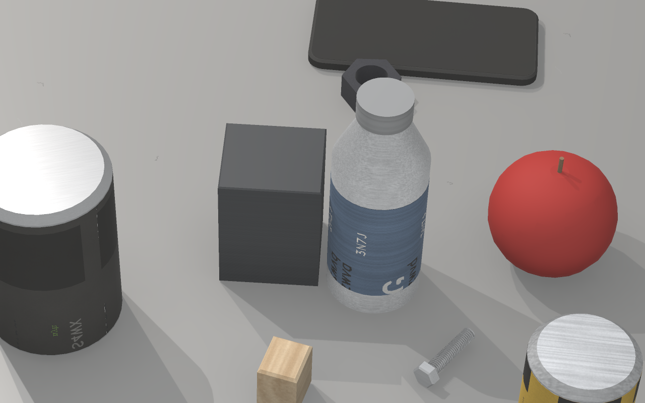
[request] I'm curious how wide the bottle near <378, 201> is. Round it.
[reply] ~5 centimeters
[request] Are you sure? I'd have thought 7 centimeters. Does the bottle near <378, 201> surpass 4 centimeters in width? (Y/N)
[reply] Y
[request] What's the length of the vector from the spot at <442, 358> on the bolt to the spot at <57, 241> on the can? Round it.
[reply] ~22 centimeters
